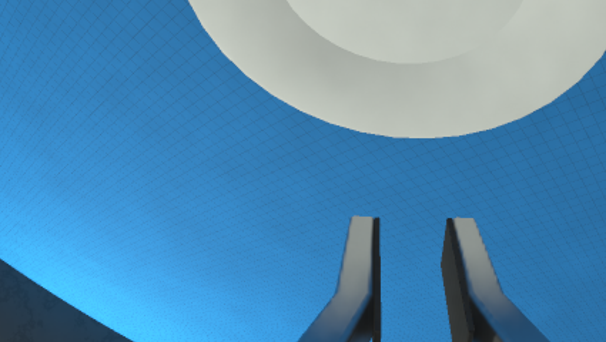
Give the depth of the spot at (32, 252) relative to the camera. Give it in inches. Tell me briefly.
27.7 in from the camera.
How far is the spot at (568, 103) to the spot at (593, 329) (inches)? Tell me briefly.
approx 13.6 in
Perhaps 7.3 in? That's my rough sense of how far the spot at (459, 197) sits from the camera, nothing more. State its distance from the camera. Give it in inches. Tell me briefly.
Approximately 14.3 in.
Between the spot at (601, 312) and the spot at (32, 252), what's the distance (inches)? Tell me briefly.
Looks like 30.5 in.
